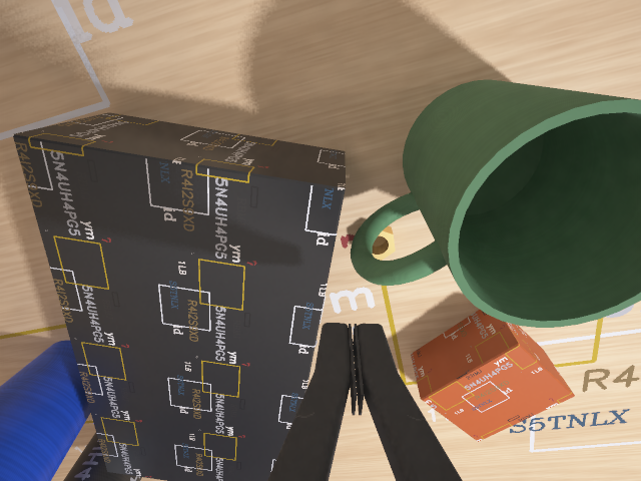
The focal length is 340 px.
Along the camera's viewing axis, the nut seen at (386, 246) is 0.204 m out.
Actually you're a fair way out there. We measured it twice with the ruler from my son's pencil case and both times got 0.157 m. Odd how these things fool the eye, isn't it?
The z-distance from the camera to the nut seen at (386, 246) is 0.157 m.
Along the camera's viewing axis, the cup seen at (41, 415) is 0.166 m out.
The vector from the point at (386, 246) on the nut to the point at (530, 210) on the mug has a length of 0.059 m.
